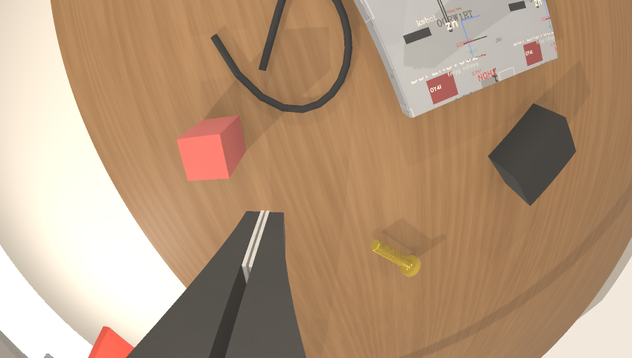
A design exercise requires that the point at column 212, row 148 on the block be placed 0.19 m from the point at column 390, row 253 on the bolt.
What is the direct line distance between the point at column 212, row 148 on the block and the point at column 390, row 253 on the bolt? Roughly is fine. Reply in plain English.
Straight line: 0.15 m.
